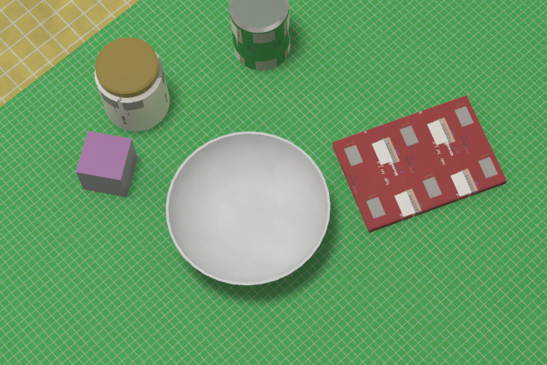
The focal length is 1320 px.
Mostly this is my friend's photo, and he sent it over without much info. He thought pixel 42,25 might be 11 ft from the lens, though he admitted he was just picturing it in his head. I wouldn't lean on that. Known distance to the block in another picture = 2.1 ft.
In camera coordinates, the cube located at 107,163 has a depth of 5.3 ft.
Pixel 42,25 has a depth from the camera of 8.3 ft.
